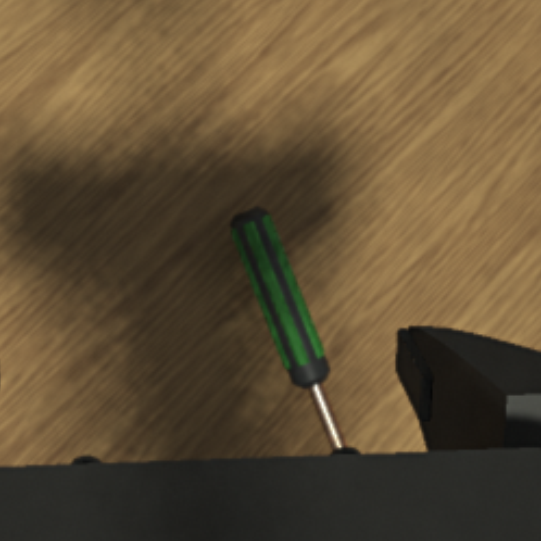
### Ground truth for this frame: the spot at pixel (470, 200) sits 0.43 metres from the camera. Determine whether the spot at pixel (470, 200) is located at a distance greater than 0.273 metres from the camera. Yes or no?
yes

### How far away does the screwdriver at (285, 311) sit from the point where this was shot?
0.386 metres

